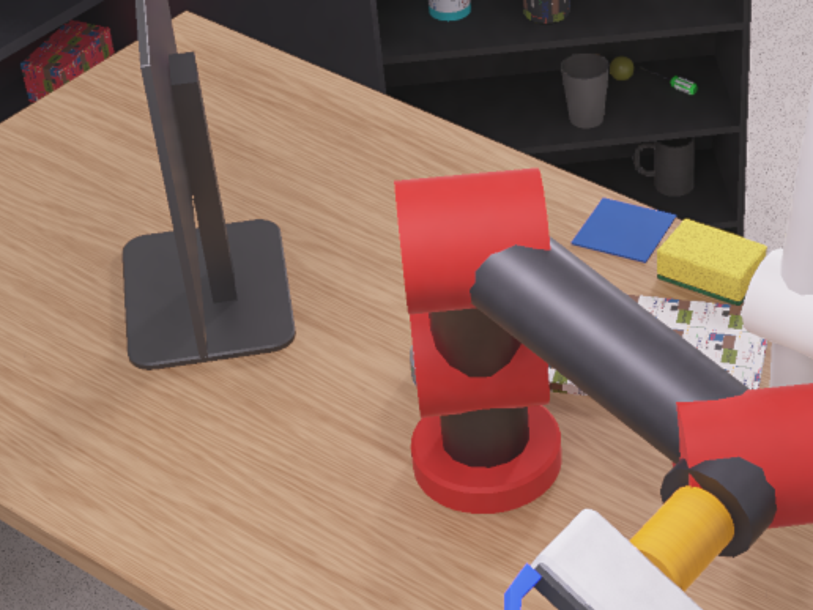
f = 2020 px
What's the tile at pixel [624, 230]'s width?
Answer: 9 cm
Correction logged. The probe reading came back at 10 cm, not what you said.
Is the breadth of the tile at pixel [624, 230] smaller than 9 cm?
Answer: no
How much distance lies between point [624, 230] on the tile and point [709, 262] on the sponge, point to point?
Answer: 16 cm
